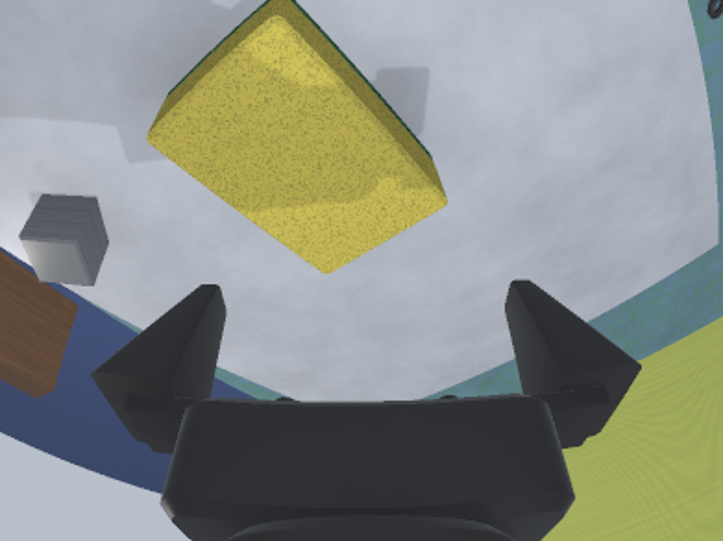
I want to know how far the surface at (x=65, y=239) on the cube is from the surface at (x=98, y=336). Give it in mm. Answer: approx. 2103 mm
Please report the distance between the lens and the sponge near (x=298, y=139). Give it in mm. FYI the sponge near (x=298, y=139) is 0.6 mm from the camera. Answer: That 0.6 mm doesn't fit this picture. I'd estimate 159 mm.
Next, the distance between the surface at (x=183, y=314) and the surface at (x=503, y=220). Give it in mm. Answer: approx. 193 mm
